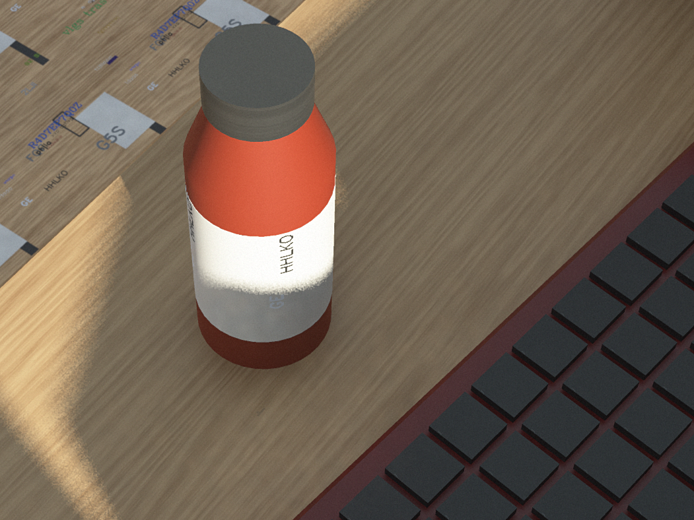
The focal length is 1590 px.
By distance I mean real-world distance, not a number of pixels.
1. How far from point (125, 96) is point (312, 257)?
117.8cm.
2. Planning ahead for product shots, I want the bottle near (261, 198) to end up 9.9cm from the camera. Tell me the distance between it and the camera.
42.3cm.
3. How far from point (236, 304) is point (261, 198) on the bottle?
4.9cm.
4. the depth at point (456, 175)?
53.5cm.
